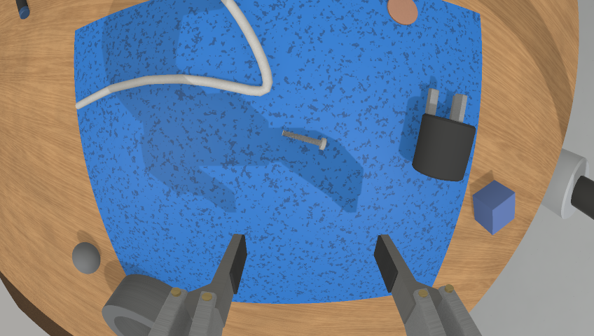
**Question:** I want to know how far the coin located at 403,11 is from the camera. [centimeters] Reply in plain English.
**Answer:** The camera depth at the coin located at 403,11 is 12.1 cm.

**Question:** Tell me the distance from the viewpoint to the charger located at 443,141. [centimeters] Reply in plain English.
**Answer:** The charger located at 443,141 is at a depth of 12.2 cm.

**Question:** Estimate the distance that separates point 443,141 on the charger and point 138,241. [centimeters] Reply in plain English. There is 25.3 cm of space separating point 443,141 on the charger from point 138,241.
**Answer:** The Euclidean distance from point 443,141 on the charger to point 138,241 measures 25.3 cm.

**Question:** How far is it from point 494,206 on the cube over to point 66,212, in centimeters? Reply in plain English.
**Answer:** The vector from point 494,206 on the cube to point 66,212 has a length of 41.1 cm.

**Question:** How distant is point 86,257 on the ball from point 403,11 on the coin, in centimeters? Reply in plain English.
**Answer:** Measured point to point, point 403,11 on the coin and point 86,257 on the ball are 34.1 cm apart.

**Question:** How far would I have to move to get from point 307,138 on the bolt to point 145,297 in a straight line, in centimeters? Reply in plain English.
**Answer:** The segment joining point 307,138 on the bolt and point 145,297 has a length of 20.4 cm.

